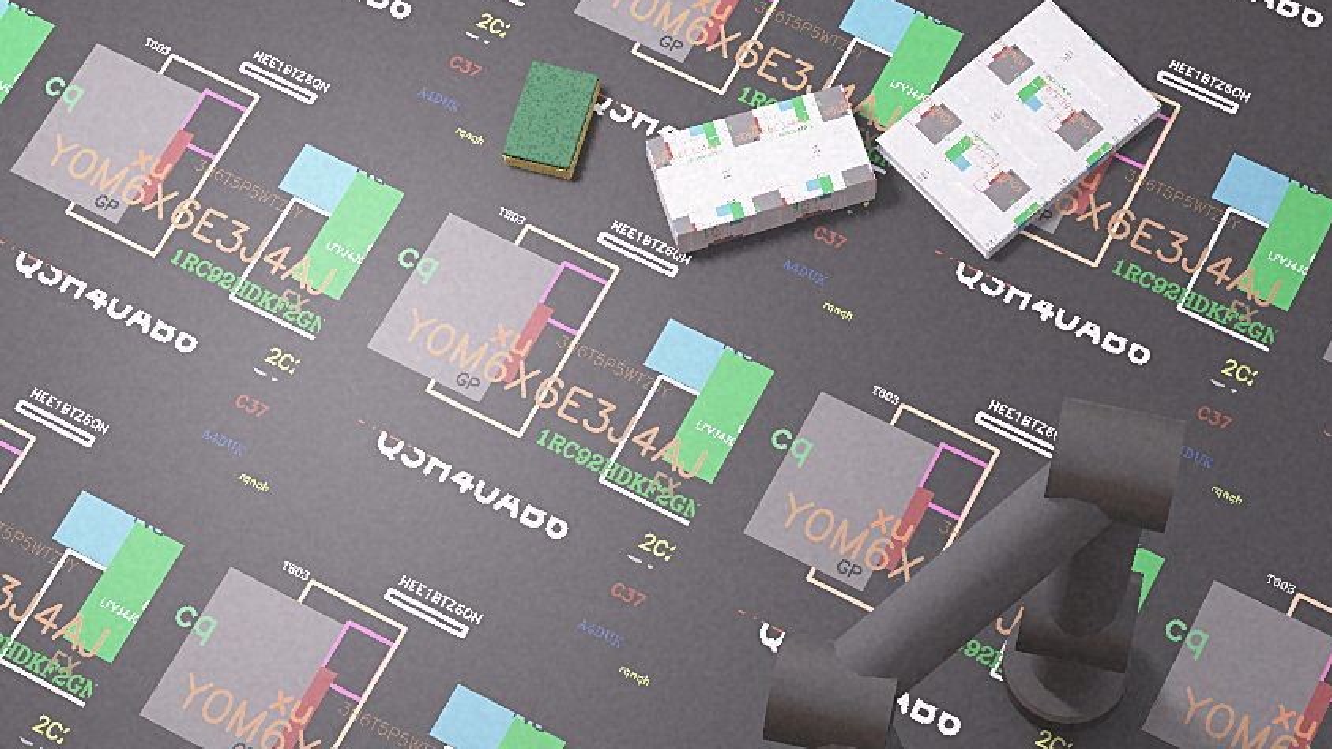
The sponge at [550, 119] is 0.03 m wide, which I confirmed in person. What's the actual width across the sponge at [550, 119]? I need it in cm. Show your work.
Real size = 3.0 cm (given)
No estimate is needed, so the answer is 3.0 cm.
